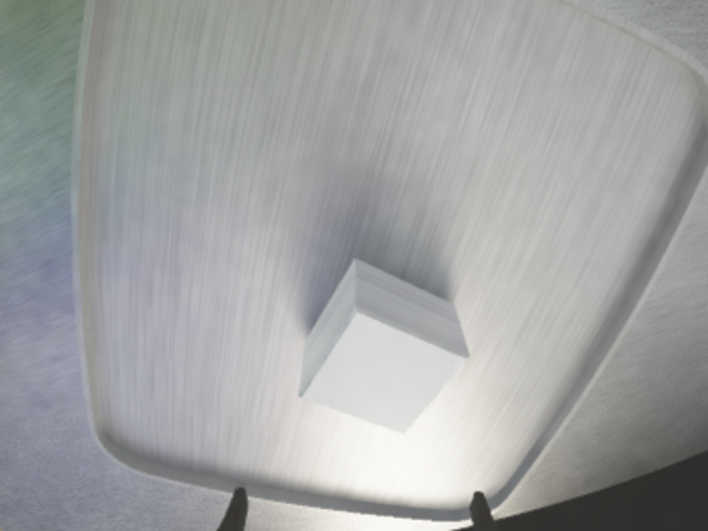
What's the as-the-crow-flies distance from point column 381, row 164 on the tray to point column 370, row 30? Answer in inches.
2 inches
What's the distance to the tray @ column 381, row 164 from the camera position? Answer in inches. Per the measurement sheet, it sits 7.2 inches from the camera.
7.2 inches
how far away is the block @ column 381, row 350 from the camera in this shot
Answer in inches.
7 inches
